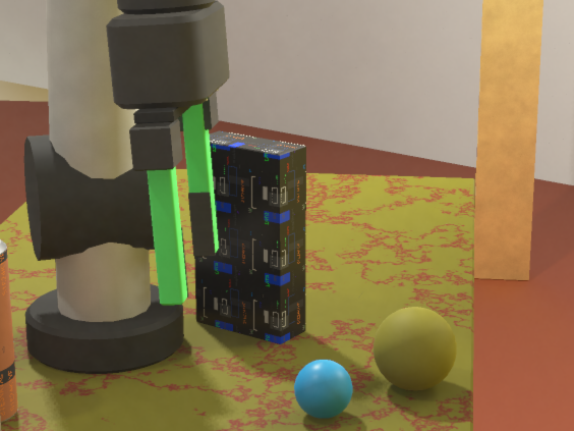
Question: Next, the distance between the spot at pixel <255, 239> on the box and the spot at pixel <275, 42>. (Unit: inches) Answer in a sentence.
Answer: That's roughly 152.3 inches.

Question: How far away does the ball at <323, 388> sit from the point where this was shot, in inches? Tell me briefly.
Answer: Approximately 38.5 inches.

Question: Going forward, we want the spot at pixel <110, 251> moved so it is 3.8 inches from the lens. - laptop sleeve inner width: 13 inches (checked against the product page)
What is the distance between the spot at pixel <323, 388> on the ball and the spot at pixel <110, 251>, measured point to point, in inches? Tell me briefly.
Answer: About 8.5 inches.

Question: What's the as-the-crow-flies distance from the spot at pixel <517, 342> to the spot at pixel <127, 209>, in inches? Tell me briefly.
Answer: ~84.1 inches

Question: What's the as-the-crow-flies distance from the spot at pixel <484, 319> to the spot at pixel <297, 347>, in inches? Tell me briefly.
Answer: Straight line: 84.2 inches.

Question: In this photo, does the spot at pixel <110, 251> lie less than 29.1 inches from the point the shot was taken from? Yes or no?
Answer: No

